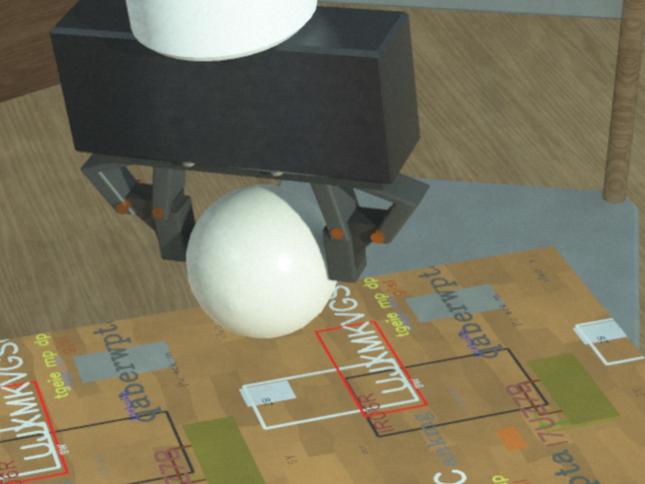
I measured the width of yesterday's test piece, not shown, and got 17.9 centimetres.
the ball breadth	5.1 centimetres
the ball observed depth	69.2 centimetres
